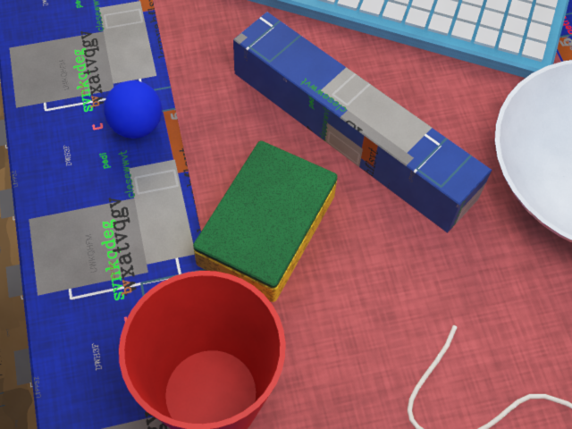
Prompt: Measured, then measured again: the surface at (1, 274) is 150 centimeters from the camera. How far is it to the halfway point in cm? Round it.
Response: 75 centimeters.

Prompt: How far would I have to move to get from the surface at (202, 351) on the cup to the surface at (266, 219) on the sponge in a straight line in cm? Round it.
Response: 10 centimeters.

